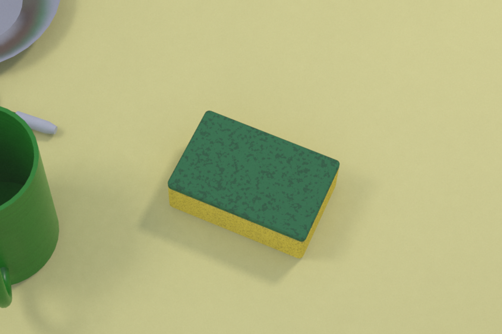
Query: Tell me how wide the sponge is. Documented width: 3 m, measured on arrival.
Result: That 3 m doesn't fit this picture. I'd estimate 3in.
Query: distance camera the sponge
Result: 33in
